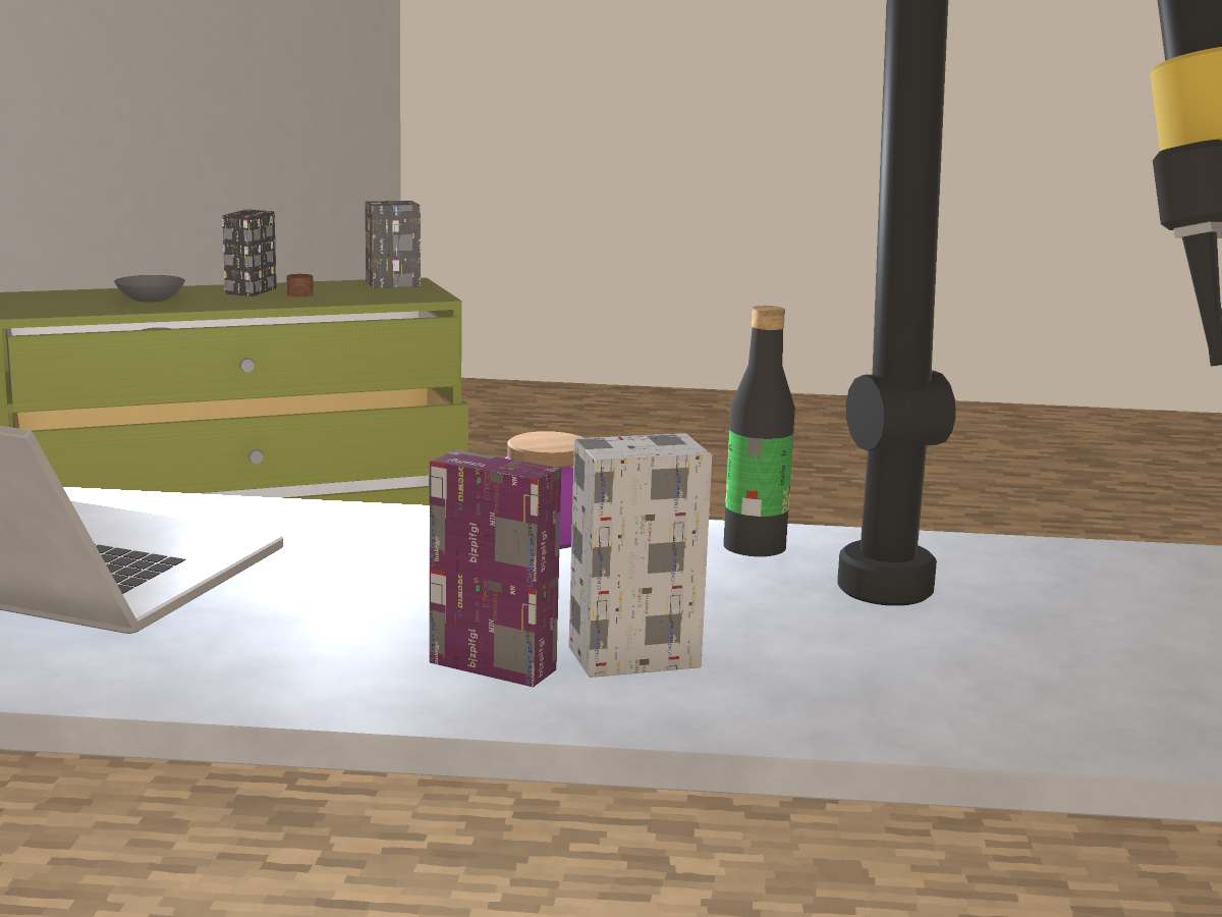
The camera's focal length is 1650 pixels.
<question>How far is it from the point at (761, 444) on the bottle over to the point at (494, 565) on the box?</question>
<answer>0.37m</answer>
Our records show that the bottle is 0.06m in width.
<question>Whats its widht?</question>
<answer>0.06m</answer>
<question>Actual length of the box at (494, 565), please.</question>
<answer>0.18m</answer>
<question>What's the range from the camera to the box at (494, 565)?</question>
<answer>1.27m</answer>
